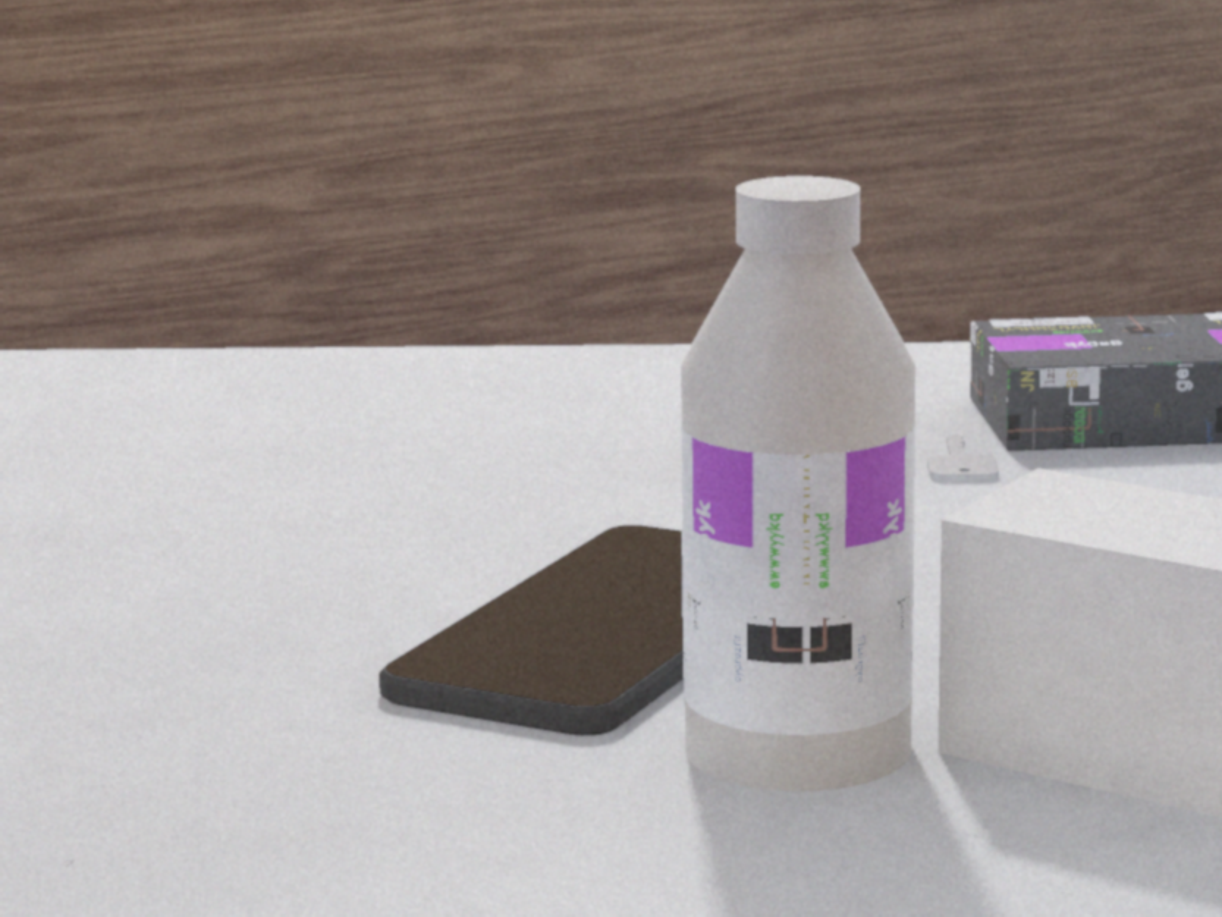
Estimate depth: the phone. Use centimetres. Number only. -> 79.9
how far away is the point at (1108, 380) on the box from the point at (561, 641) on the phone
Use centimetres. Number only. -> 27.9
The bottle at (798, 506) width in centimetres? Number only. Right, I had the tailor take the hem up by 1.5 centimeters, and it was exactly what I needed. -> 5.7
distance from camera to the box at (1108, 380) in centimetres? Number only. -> 100
